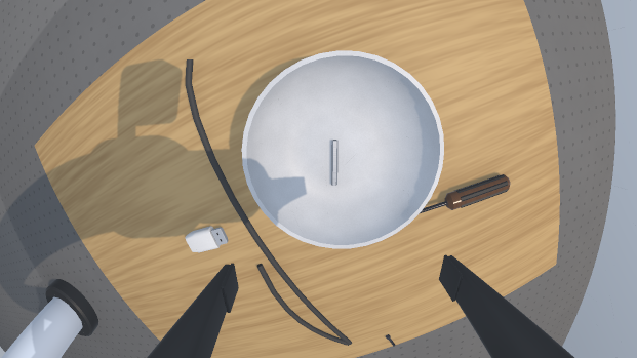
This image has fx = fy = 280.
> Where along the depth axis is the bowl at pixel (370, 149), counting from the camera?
It's 19.5 cm away.
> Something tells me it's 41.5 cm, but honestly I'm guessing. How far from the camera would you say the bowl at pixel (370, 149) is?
It's 19.5 cm away.
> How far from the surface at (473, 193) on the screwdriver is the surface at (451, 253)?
~6.6 cm
